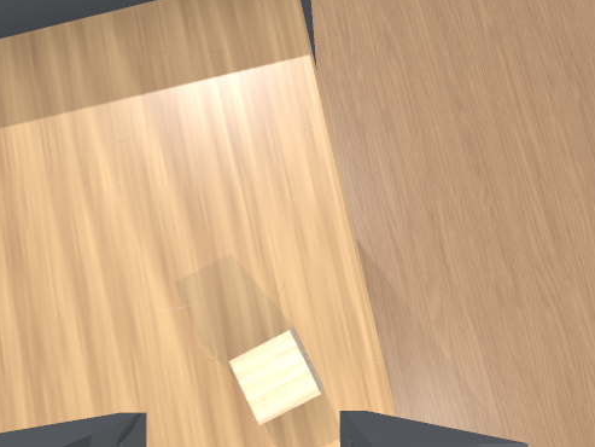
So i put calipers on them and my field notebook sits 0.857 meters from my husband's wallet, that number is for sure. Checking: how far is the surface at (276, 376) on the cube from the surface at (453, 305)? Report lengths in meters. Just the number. 1.024
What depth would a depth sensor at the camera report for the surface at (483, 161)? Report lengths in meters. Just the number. 1.29
